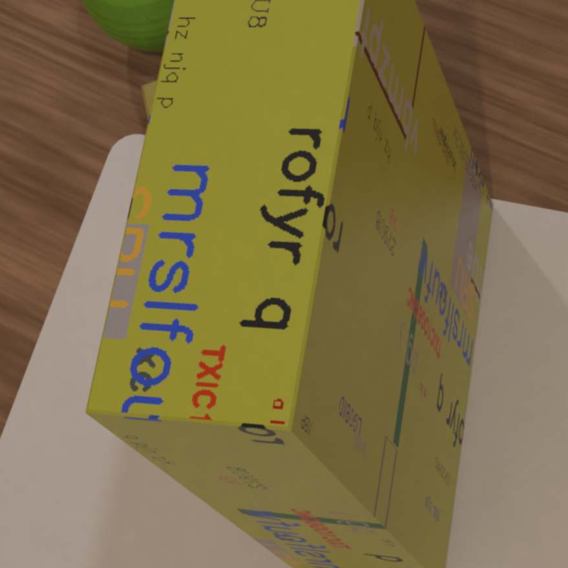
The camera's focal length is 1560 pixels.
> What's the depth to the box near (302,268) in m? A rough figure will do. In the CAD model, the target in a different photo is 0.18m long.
Depth: 0.41m.
